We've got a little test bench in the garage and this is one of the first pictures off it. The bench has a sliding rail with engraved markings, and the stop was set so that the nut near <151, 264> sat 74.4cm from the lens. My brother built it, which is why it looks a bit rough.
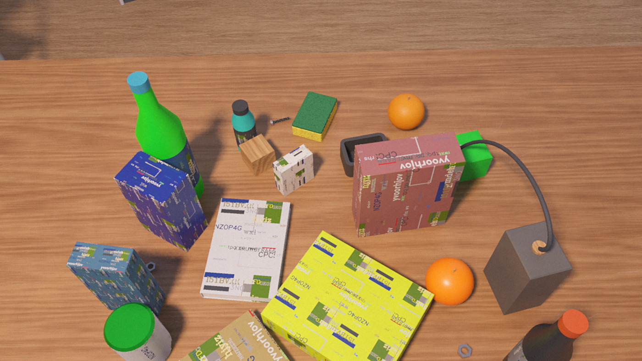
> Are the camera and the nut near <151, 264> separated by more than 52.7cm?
yep
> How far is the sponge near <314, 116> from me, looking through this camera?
86cm
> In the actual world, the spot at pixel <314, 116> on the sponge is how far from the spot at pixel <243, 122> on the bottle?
12.6cm
